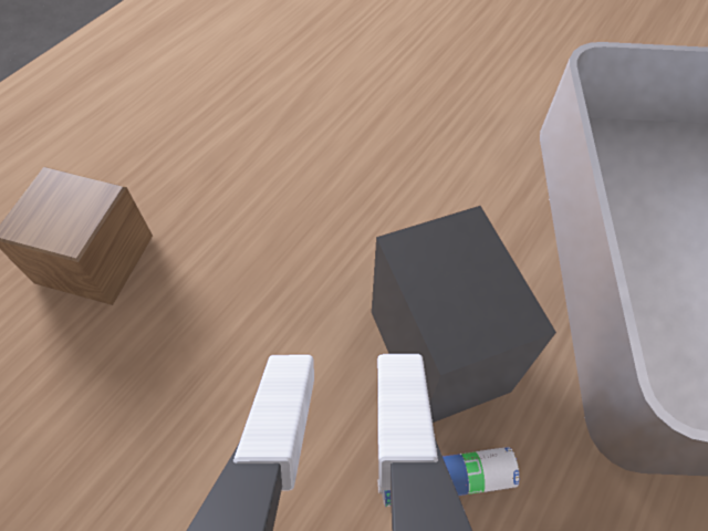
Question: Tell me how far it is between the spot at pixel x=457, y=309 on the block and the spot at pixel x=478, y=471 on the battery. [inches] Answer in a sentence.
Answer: In the real scene, the spot at pixel x=457, y=309 on the block and the spot at pixel x=478, y=471 on the battery are separated by 2.5 inches, point to point.

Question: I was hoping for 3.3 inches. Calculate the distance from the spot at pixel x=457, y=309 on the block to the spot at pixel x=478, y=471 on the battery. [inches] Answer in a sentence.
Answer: The distance from the spot at pixel x=457, y=309 on the block to the spot at pixel x=478, y=471 on the battery is 2.5 inches.

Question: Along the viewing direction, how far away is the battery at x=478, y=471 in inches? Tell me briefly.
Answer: The scene depth at the battery at x=478, y=471 is 8 inches.

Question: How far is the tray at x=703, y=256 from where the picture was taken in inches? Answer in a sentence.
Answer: The z-distance from the camera to the tray at x=703, y=256 is 10.4 inches.

